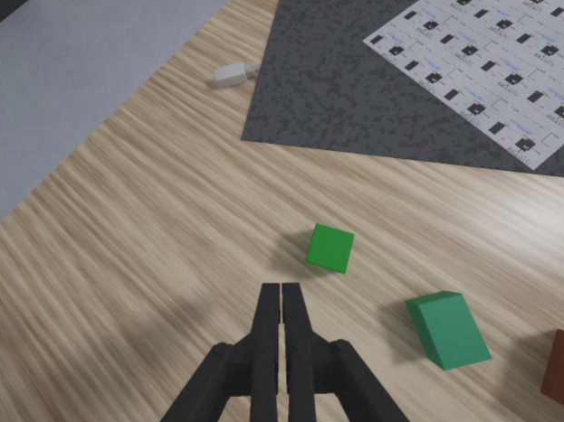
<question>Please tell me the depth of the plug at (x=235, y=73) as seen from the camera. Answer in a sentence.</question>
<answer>The plug at (x=235, y=73) is at a depth of 232 mm.</answer>
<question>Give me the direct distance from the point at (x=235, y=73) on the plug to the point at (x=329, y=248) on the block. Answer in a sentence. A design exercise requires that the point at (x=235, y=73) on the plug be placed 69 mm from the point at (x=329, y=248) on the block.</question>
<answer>The segment joining the point at (x=235, y=73) on the plug and the point at (x=329, y=248) on the block has a length of 212 mm.</answer>
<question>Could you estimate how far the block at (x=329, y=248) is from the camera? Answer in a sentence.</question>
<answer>The z-distance from the camera to the block at (x=329, y=248) is 159 mm.</answer>
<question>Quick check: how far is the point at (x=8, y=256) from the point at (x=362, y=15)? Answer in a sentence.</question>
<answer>The 3D distance between the point at (x=8, y=256) and the point at (x=362, y=15) comes to 467 mm.</answer>
